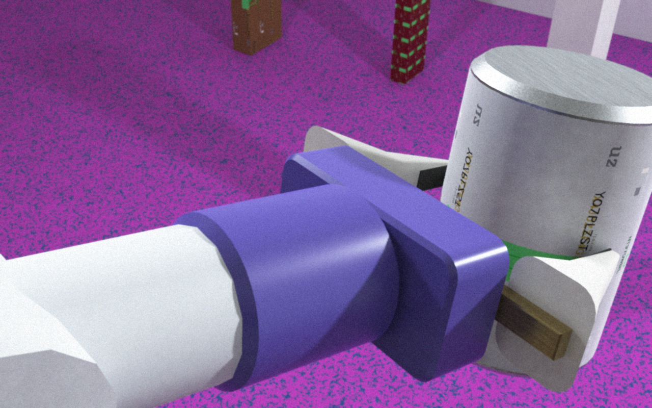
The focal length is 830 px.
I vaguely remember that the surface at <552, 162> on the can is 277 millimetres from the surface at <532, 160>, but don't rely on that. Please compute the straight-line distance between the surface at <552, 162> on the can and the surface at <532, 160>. 7 millimetres
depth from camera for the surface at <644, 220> 2107 millimetres
